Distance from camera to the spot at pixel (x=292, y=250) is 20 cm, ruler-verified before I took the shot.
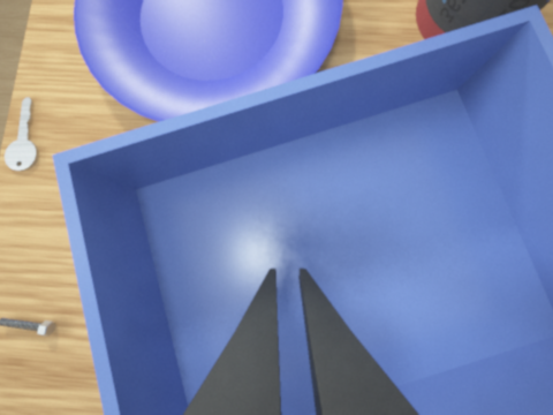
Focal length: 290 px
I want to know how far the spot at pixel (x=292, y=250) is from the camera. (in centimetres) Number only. 20
